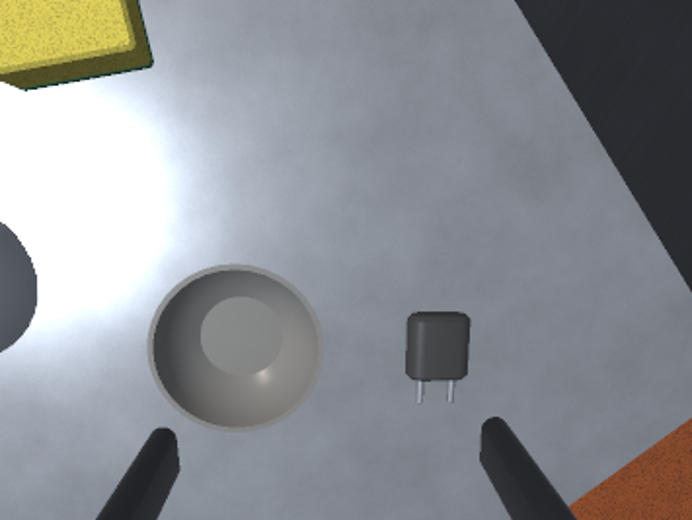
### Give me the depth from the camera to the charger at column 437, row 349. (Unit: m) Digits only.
0.299

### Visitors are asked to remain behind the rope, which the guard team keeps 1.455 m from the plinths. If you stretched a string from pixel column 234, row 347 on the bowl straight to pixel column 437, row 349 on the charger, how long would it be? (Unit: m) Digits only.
0.118

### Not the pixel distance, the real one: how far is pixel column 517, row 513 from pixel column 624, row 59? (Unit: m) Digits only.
0.285

